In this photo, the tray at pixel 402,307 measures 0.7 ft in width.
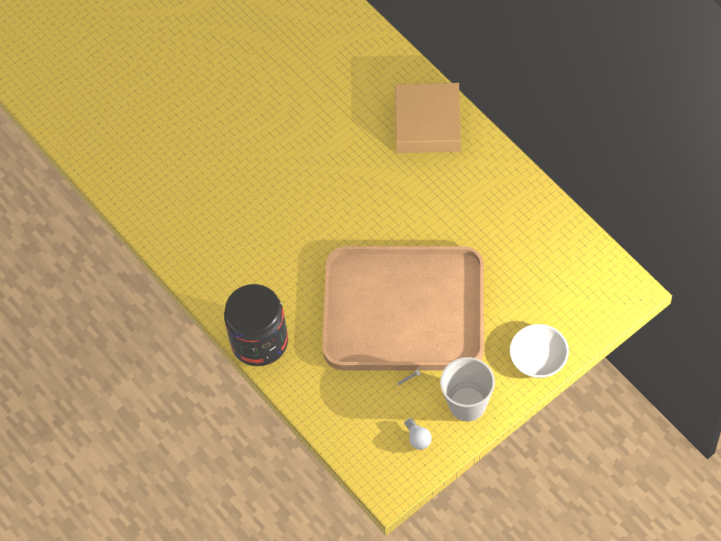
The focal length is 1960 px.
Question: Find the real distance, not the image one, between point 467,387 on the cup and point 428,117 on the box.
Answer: 1.3 ft.

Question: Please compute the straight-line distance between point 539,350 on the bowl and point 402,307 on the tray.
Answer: 0.6 ft.

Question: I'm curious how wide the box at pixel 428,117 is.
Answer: 0.3 ft.

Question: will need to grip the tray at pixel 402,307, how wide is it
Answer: 0.7 ft.

